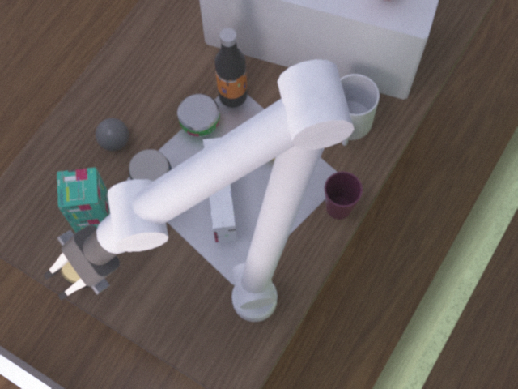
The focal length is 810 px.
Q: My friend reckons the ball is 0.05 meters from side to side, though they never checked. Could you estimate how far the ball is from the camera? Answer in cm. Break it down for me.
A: True span ~ 6.3 cm
Endpoints: (95, 134), (128, 134)
Span in the image = 128 - 95 = 33 px
Distance = focal length * true span / span in the image = 810 * 6.3 / 33 = 154.6 cm
